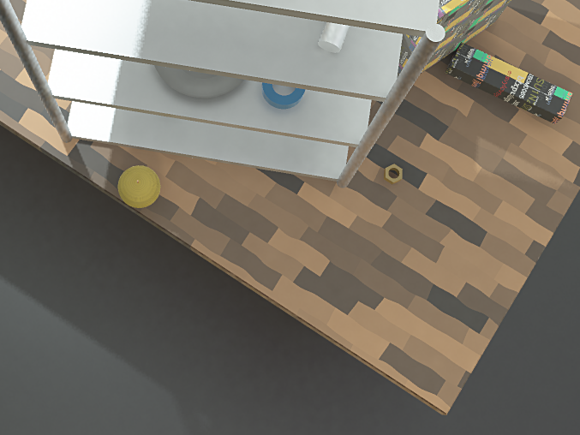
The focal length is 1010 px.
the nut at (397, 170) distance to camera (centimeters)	157.5
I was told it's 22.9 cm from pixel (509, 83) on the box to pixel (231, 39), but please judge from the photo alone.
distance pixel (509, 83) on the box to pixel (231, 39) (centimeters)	59.4
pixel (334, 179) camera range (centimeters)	156
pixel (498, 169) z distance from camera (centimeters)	159.6
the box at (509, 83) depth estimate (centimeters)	158.6
